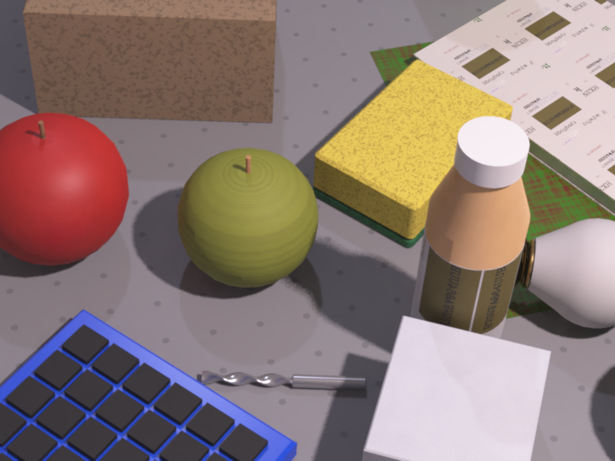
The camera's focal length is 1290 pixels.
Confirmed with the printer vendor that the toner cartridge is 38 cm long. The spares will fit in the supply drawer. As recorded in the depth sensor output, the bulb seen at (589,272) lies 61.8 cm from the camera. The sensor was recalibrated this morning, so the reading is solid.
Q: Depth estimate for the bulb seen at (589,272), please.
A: 61.8 cm
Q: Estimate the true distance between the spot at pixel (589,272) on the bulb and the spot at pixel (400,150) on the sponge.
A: 12.8 cm
